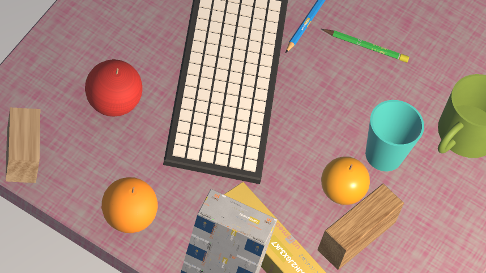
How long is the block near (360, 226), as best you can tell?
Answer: The longest visible dimension of the block near (360, 226) is 0.12 metres.
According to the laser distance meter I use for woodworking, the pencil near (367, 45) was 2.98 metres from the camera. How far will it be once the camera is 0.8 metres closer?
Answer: Going by the figure you gave, it's 2.18 metres.
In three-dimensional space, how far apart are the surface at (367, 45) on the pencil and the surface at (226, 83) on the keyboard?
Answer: A string stretched from the surface at (367, 45) on the pencil to the surface at (226, 83) on the keyboard would measure 0.22 metres.
